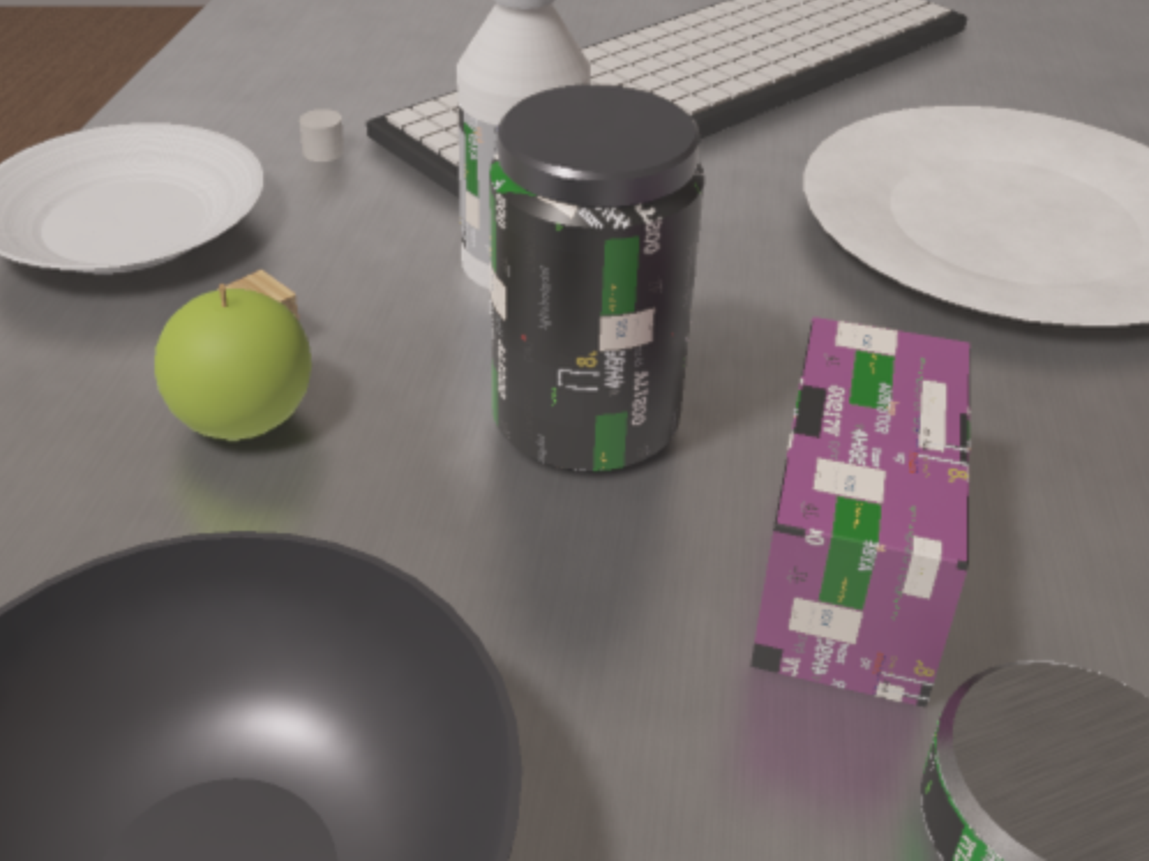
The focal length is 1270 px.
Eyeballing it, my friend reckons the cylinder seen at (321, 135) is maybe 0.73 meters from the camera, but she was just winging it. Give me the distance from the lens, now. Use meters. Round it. 0.75
